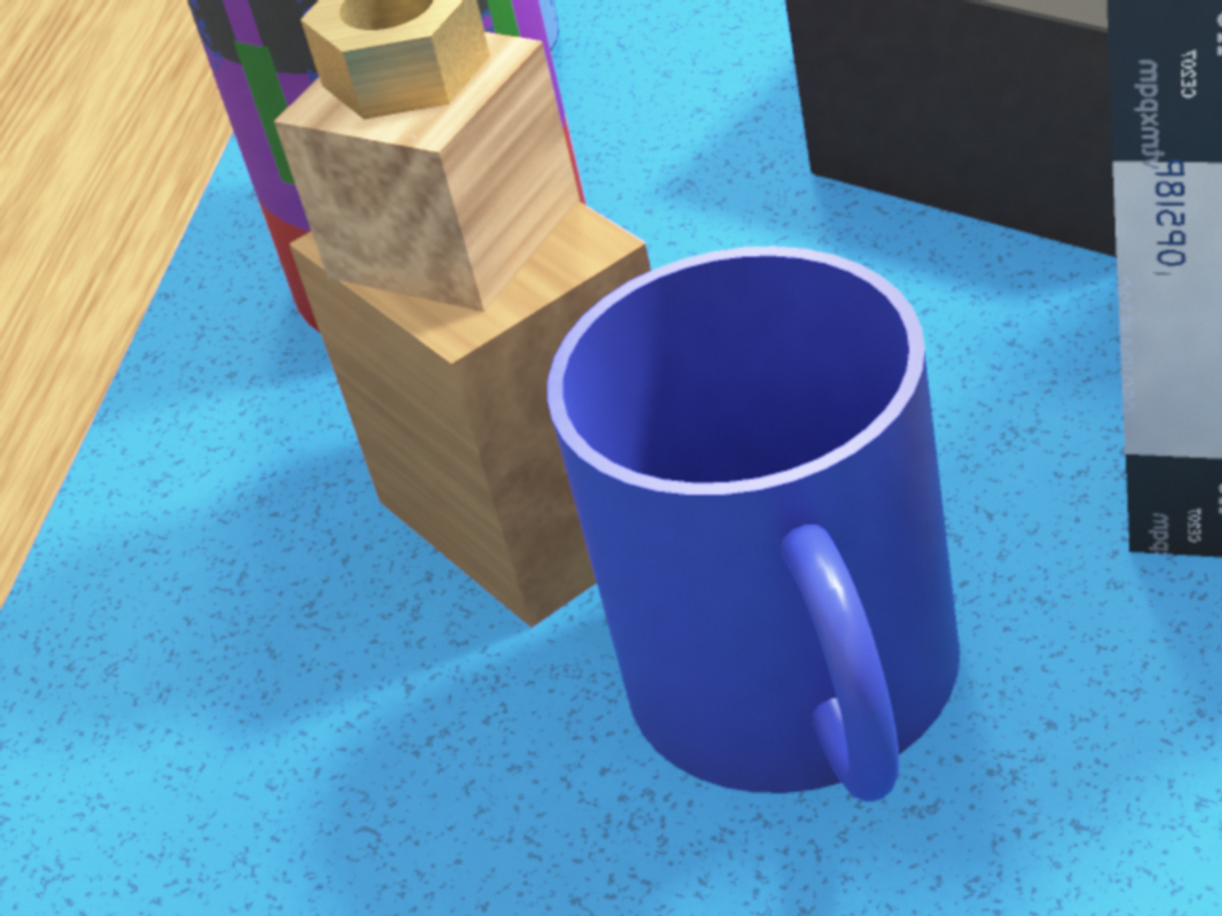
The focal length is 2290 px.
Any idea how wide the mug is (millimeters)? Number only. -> 74
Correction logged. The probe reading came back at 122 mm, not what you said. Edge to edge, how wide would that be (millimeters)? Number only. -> 122
